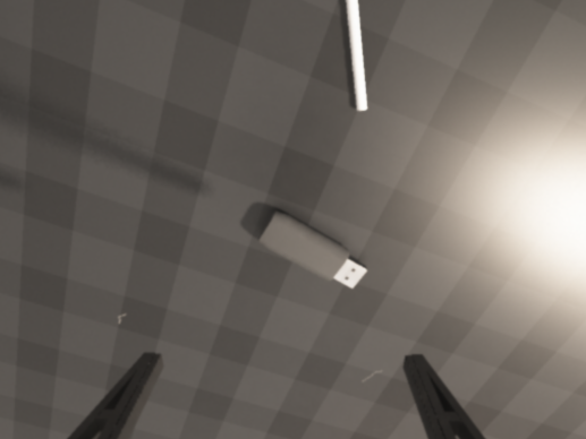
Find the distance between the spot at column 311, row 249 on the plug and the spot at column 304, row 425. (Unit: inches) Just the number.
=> 5.2
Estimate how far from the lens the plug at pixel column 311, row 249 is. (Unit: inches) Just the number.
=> 5.8
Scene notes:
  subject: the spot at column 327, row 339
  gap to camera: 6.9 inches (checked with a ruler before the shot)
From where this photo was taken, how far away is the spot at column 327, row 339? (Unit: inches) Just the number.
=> 6.9
